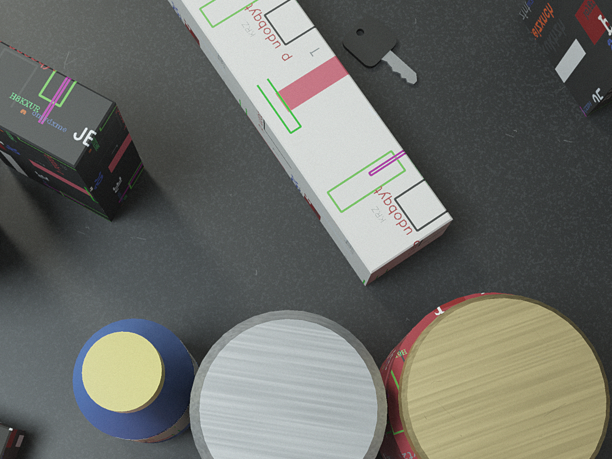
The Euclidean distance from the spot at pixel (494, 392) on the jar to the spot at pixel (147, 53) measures 10 inches.
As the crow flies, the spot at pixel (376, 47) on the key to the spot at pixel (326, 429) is 8.8 inches.
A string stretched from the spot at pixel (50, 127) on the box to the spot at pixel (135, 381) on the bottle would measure 4.3 inches.
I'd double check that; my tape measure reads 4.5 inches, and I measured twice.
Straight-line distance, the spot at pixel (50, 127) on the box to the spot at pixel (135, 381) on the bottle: 4.5 inches.
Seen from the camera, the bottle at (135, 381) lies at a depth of 17.1 inches.
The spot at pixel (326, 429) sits 16.7 inches from the camera.
